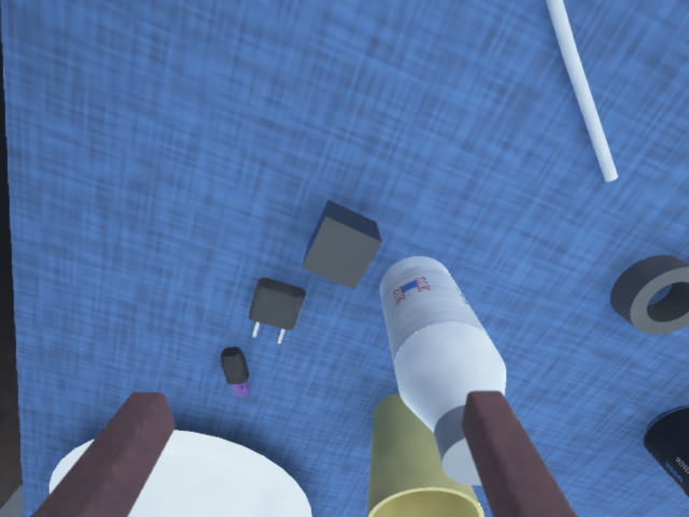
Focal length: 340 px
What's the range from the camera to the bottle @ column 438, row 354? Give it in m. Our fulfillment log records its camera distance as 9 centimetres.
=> 0.09 metres
